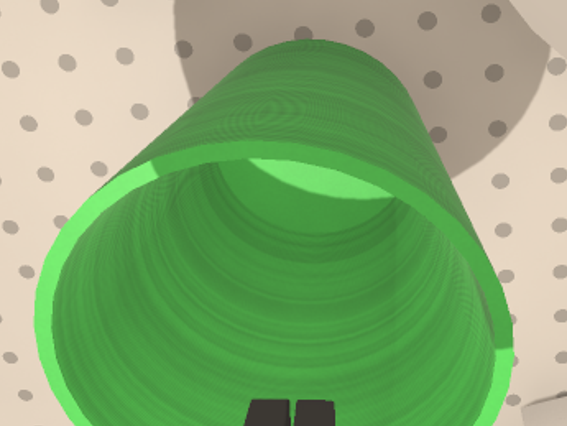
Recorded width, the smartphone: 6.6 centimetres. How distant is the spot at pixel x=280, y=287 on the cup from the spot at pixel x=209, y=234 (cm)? 2.2
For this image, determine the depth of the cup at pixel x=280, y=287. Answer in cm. 20.4
